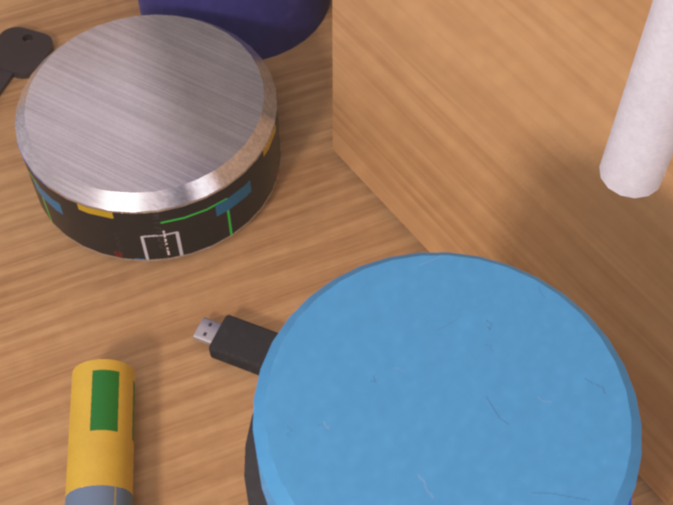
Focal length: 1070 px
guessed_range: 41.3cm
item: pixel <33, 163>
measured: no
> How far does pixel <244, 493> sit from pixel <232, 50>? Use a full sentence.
The Euclidean distance from pixel <232, 50> to pixel <244, 493> measures 14.5cm.
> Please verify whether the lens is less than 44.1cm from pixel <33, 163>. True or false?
True
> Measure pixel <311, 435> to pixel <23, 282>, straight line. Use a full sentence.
The direct distance between pixel <311, 435> and pixel <23, 282> works out to 21cm.
